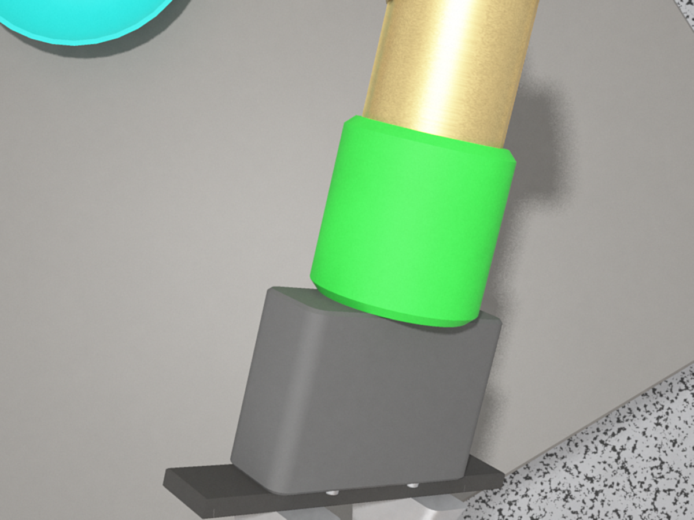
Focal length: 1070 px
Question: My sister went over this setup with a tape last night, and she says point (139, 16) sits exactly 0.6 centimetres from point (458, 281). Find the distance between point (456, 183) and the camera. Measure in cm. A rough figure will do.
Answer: I'd estimate 30 centimetres.

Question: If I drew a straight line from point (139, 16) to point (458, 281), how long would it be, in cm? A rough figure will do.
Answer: It looks closer to 43 centimetres, so I'd double-check that 0.6 centimetres.

